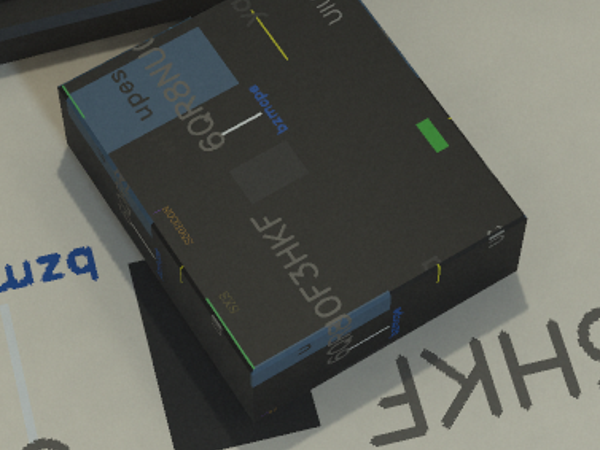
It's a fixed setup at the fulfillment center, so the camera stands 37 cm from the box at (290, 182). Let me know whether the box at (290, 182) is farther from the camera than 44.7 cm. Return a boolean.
false
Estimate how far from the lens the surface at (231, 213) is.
36.7 cm
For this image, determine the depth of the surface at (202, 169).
37.1 cm
